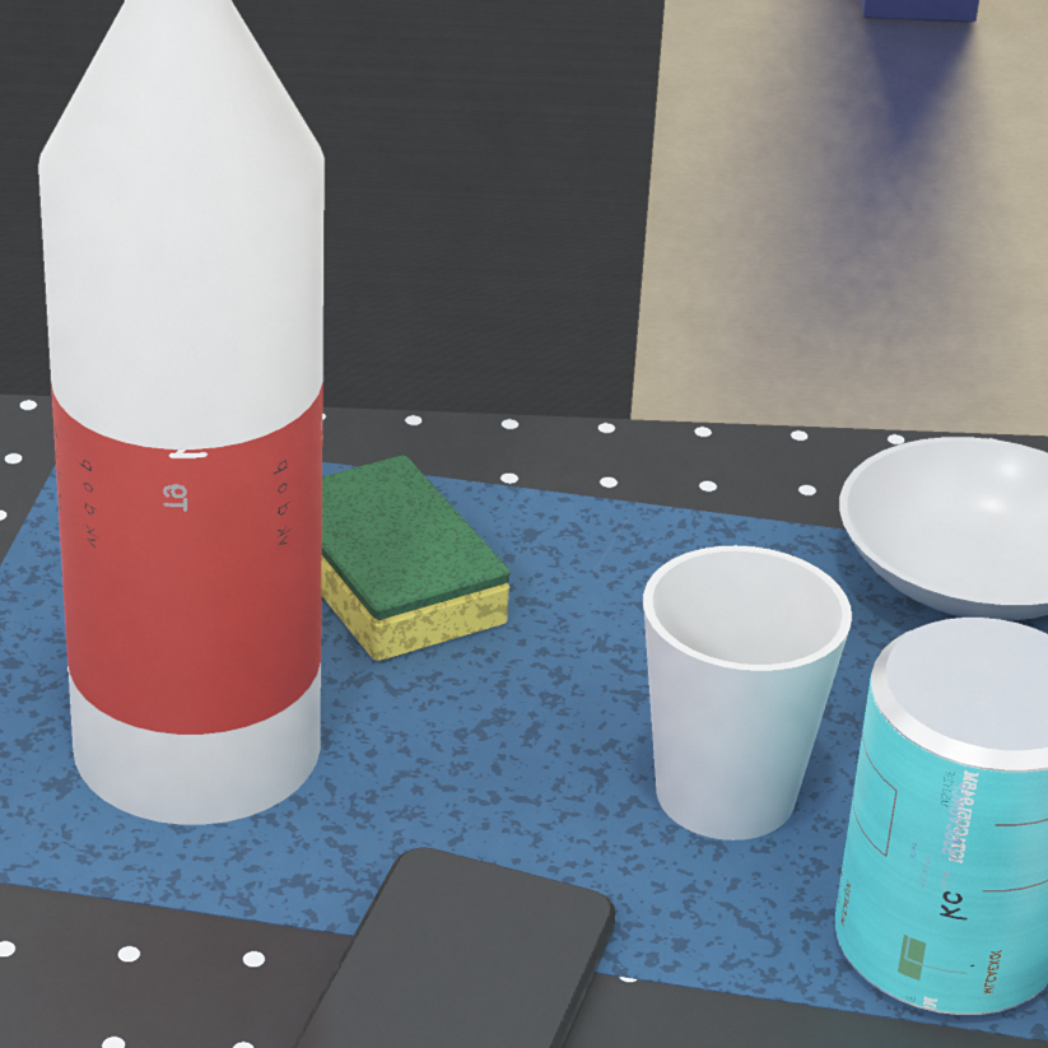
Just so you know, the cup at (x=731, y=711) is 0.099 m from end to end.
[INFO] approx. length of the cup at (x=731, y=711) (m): 0.099
